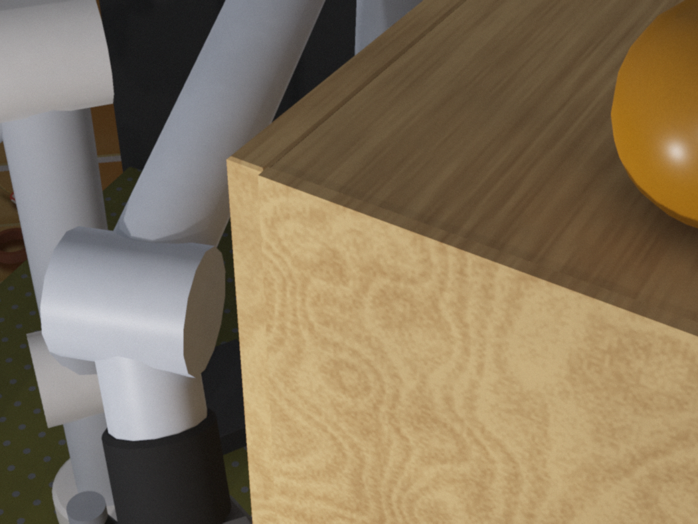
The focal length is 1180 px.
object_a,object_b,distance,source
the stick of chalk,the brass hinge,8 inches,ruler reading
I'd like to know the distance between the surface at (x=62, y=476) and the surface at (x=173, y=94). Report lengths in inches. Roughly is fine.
Estimated: 21 inches.
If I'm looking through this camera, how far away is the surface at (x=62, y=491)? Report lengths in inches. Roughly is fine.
Roughly 42 inches.
